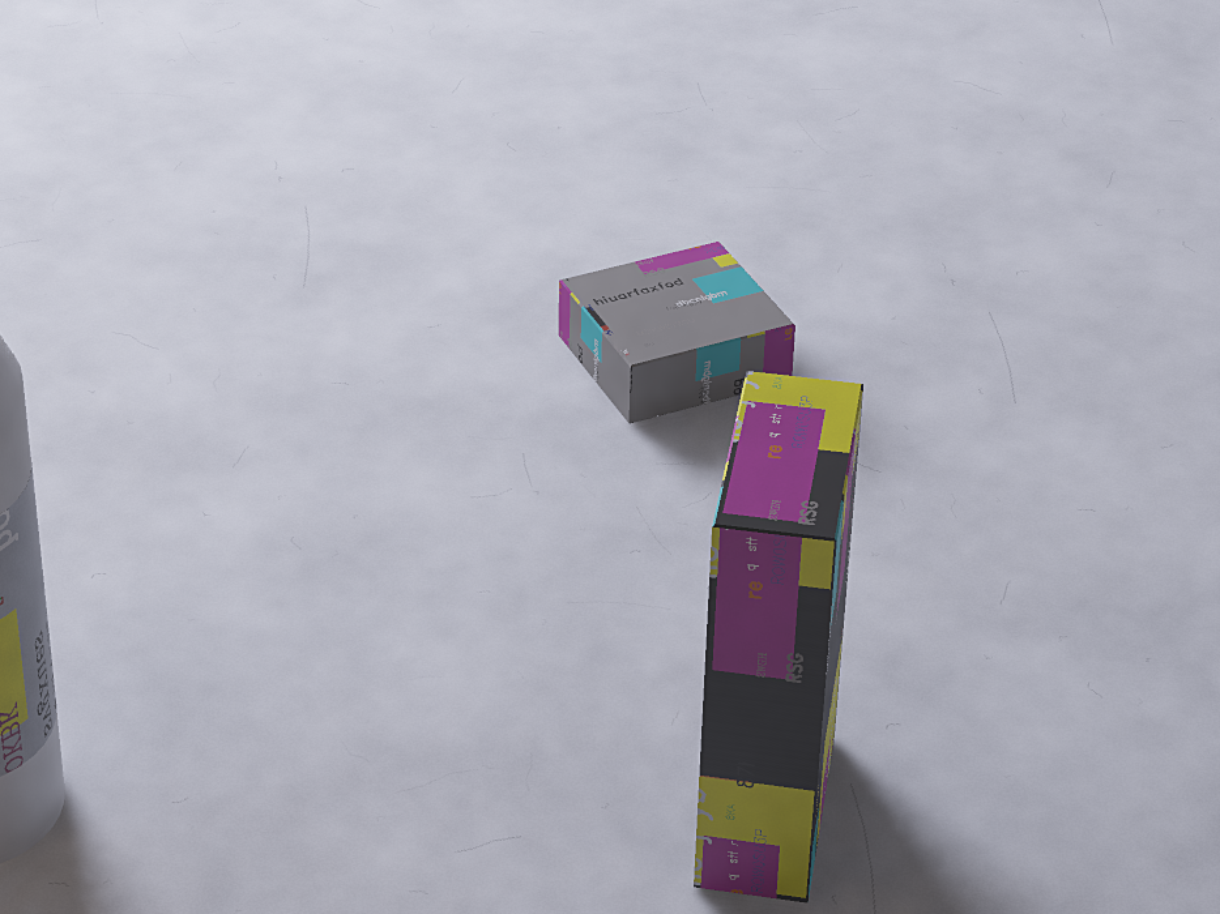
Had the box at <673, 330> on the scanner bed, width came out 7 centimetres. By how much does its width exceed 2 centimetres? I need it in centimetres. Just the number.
5
